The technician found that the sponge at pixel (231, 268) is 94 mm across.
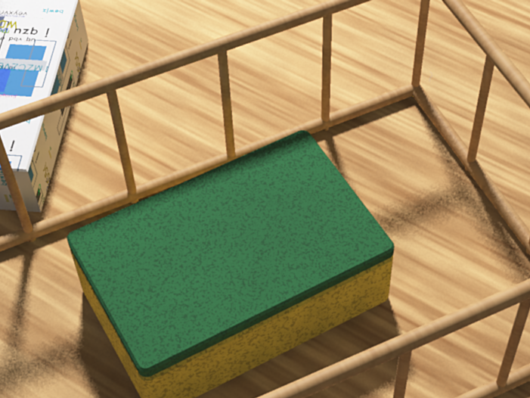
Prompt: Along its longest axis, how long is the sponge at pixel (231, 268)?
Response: 135 mm

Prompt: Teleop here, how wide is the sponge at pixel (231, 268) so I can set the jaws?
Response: 94 mm

